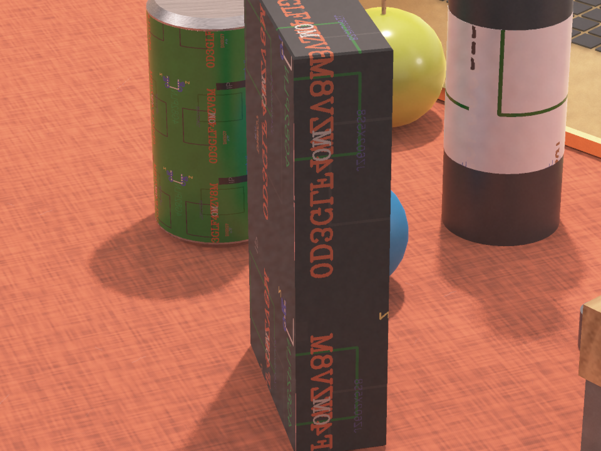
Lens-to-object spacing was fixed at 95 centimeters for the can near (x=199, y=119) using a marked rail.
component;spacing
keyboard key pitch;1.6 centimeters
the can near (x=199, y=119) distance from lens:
95 centimeters
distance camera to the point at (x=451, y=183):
98.8 centimeters
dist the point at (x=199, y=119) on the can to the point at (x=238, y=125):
1.9 centimeters
